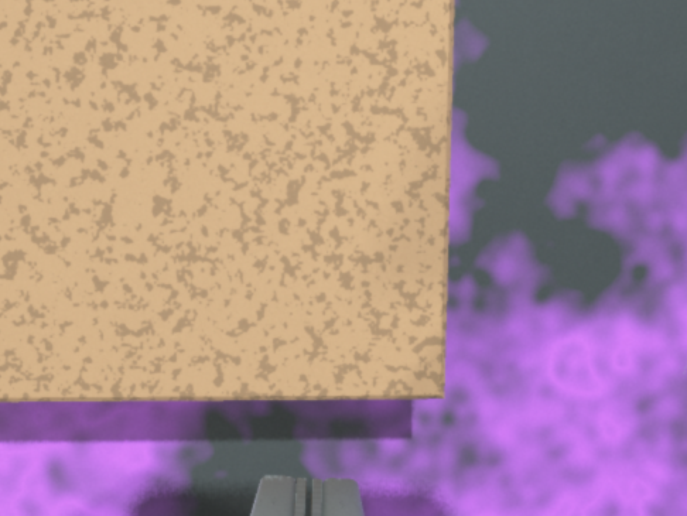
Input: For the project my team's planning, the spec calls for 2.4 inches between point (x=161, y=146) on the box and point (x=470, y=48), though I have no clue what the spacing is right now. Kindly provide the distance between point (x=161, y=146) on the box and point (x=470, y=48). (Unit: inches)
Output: 2.2 inches
